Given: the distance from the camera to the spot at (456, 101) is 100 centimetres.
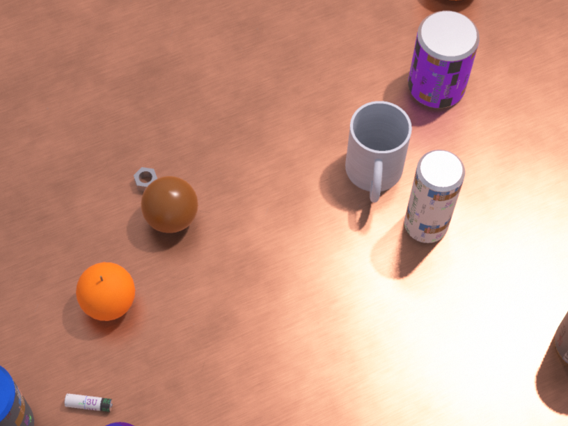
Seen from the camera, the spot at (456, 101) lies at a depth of 100 centimetres.
